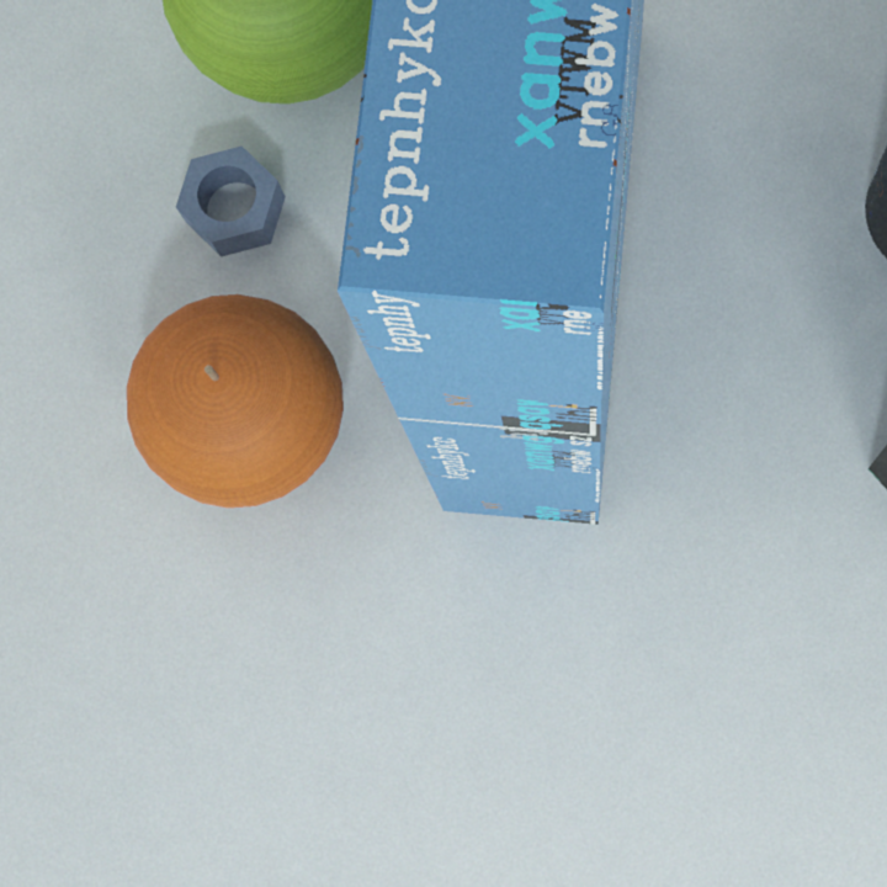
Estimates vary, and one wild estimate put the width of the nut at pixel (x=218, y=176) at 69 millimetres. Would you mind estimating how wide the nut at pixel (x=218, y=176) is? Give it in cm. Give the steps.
Depth ≈ 62.4 cm
Edge pixels: (191, 161), (270, 240)
Size in pixels = sqrt((270 - 191)^2 + (240 - 161)^2) = 112 px
Focal length ≈ 1760 px
Actual size = depth * size in pixels / focal length = 62.4 * 112 / 1760 = 4.0 cm
